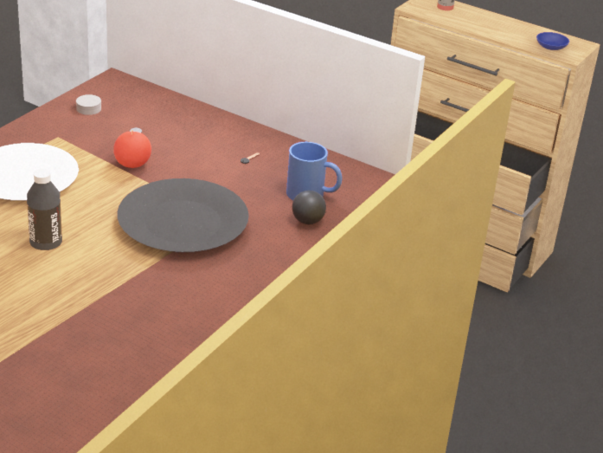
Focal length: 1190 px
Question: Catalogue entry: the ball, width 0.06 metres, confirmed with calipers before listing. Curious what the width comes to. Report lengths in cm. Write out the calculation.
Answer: True span = 6.0 cm (your figure)
So the width is 6.0 cm.
